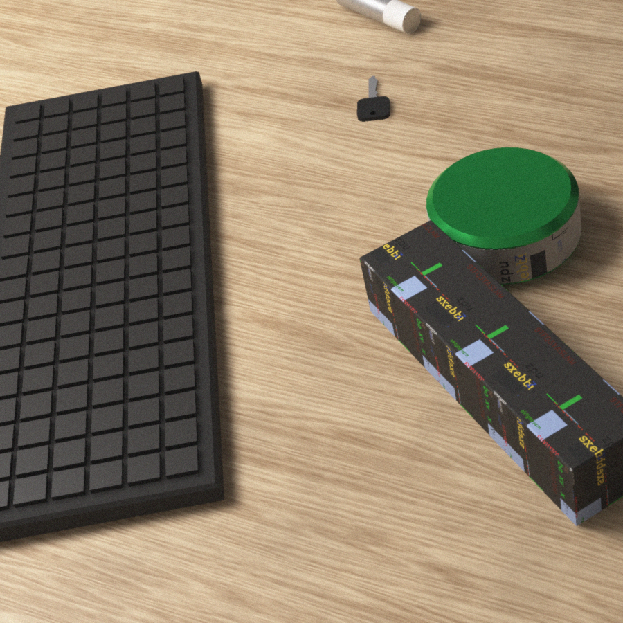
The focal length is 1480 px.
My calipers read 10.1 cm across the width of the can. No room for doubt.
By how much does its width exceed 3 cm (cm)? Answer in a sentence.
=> It works out to 7.1 cm.
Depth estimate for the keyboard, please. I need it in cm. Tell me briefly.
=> 95.9 cm.
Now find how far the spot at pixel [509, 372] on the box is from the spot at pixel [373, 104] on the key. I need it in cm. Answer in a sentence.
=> I get 34.3 cm.
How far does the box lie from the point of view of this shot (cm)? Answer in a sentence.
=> That's 83.5 cm.
